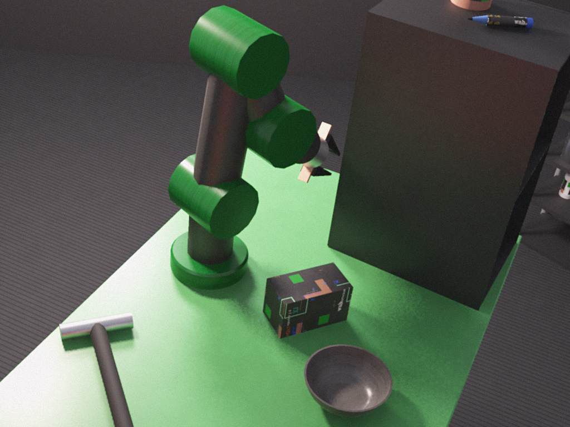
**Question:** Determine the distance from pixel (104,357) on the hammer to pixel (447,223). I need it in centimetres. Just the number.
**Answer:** 59.2

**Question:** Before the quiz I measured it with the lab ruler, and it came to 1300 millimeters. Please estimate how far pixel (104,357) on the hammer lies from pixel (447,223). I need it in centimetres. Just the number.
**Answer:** 130

